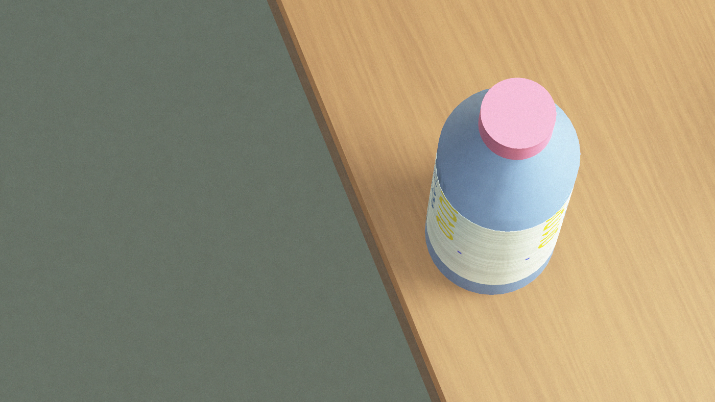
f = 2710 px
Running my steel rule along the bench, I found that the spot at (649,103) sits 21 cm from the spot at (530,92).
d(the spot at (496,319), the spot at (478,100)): 16 cm
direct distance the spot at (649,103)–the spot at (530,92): 21 cm
